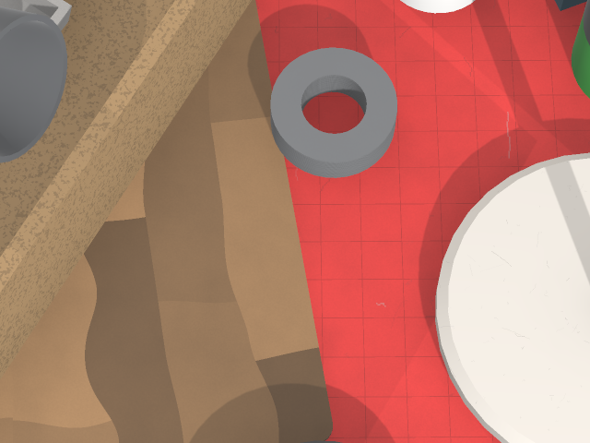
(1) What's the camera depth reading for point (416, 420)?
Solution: Roughly 84.2 cm
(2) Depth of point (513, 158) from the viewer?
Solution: Roughly 89.4 cm
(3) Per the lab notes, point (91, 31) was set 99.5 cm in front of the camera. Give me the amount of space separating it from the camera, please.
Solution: 99.5 cm
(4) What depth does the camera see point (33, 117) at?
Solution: Roughly 90 cm
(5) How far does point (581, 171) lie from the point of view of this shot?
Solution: Roughly 94.7 cm
